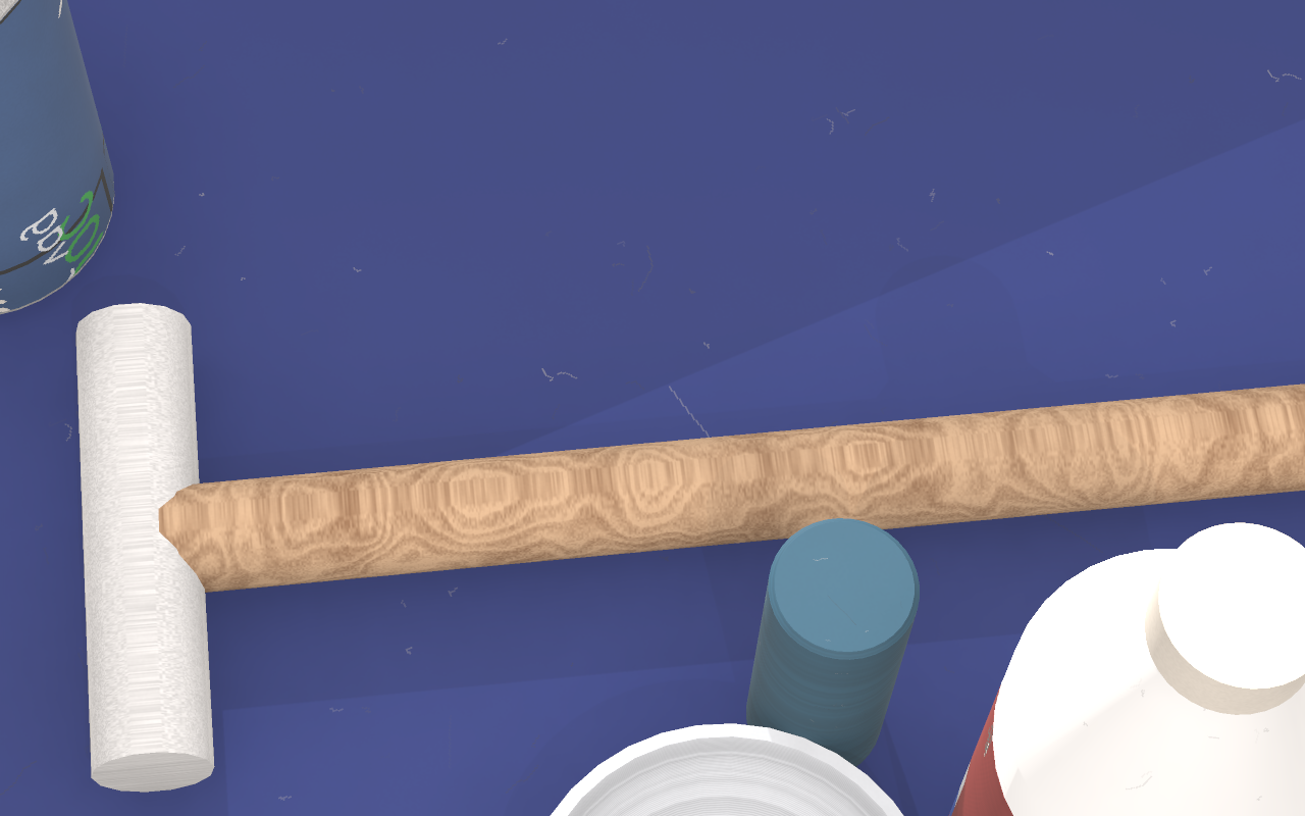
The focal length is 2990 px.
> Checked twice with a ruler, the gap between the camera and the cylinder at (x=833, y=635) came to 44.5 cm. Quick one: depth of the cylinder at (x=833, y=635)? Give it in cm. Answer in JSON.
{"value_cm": 44.5}
